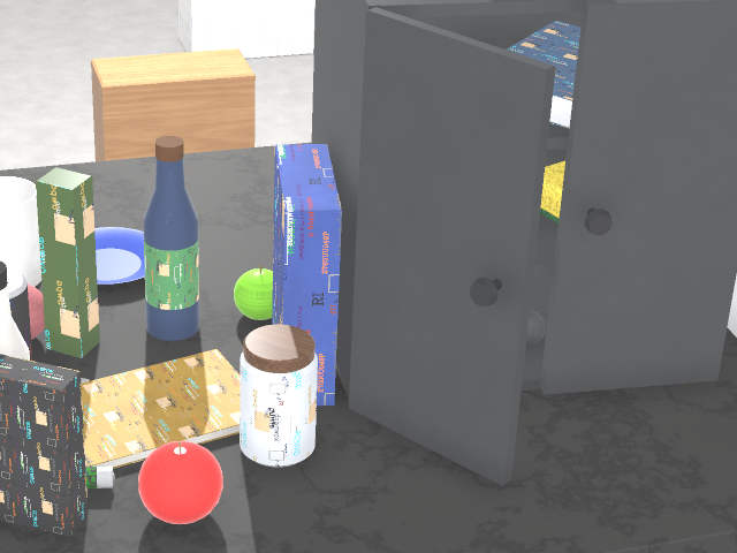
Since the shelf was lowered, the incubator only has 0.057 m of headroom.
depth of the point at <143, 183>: 2.16 m
